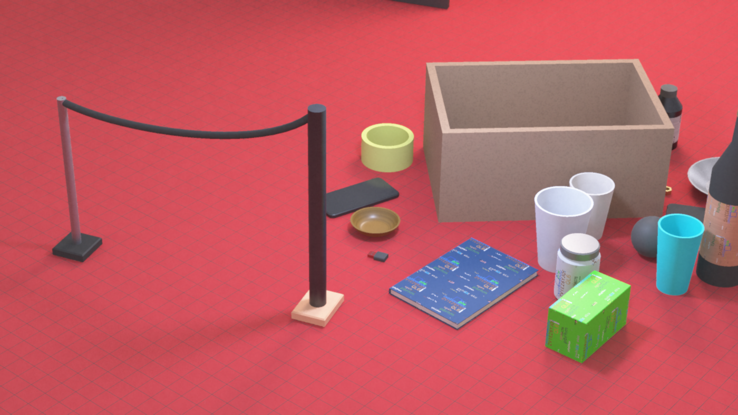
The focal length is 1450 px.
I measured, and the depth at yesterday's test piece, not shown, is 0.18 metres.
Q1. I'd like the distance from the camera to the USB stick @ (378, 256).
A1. ~2.32 metres

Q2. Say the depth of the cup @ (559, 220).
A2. ~2.24 metres

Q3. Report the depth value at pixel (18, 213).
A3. ~2.43 metres

